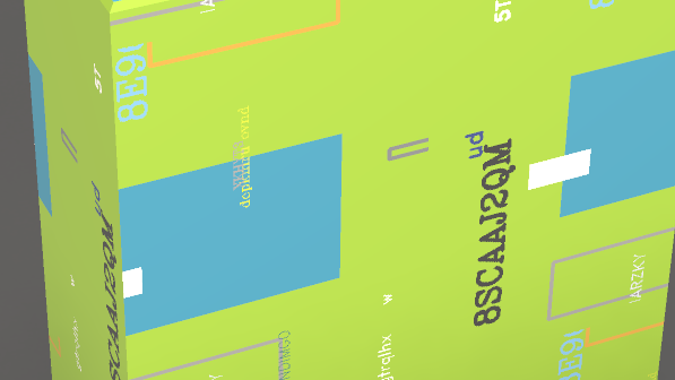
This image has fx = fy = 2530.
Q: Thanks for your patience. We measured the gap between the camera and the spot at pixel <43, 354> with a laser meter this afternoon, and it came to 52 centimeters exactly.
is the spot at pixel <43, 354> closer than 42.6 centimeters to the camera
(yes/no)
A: No
